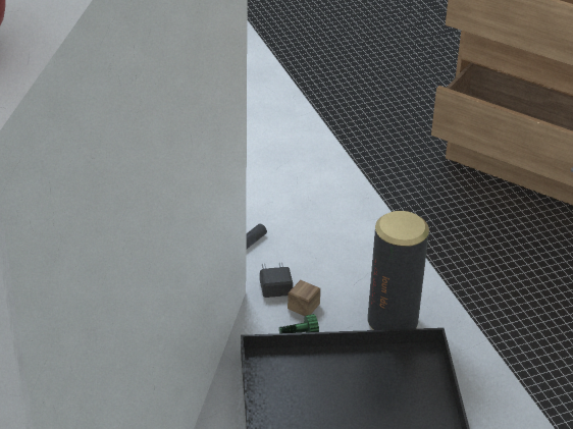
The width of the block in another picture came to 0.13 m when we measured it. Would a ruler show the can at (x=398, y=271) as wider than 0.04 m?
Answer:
yes
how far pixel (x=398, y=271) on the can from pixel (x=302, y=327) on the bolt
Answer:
0.12 m
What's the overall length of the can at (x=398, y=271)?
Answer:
0.13 m
